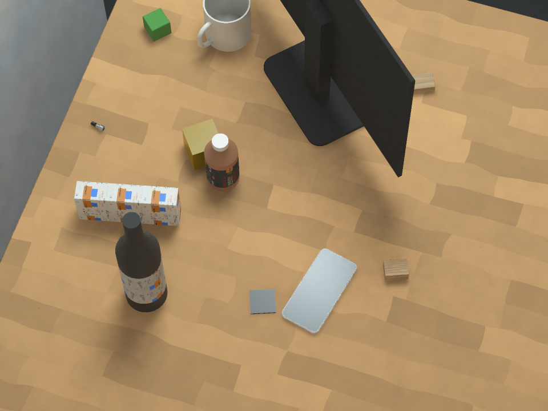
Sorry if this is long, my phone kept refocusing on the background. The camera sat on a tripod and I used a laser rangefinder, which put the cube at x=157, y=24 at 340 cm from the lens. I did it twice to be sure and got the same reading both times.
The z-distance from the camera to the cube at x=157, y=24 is 340 cm.
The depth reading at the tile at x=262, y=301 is 315 cm.
